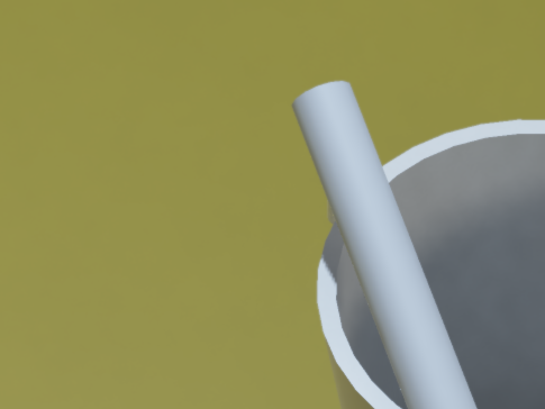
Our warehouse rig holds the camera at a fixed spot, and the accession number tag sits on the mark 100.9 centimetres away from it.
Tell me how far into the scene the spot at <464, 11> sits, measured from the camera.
101.4 centimetres

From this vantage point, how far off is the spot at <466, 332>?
58 centimetres

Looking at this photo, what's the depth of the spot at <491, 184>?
55.9 centimetres

